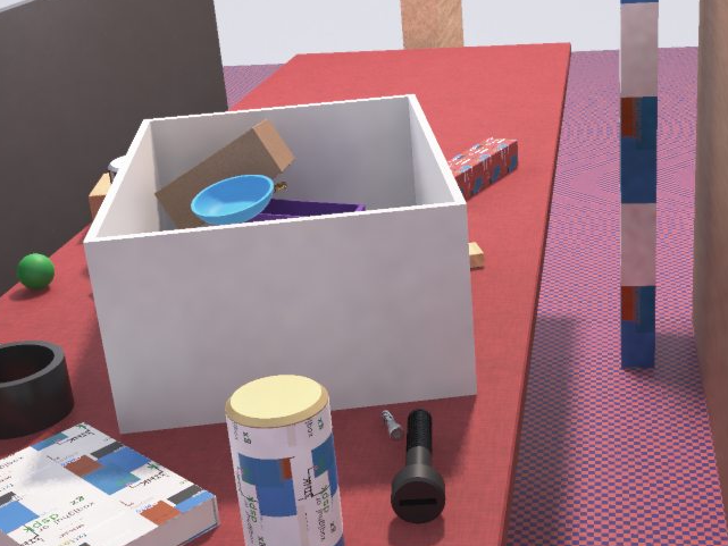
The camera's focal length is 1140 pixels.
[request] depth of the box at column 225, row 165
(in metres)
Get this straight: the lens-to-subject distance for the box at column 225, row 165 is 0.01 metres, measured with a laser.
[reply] Roughly 1.139 metres. The 0.01 metres figure must have the wrong number or unit.
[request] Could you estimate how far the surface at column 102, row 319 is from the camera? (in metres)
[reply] approx. 0.916 metres
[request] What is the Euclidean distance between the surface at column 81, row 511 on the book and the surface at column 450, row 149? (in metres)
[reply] approx. 0.994 metres
